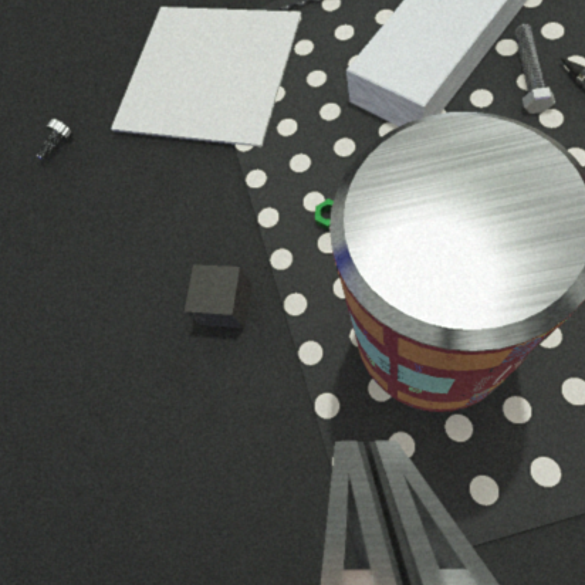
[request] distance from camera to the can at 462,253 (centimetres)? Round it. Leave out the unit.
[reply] 13
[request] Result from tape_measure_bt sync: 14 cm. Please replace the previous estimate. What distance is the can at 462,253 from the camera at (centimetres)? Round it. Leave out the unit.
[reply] 14
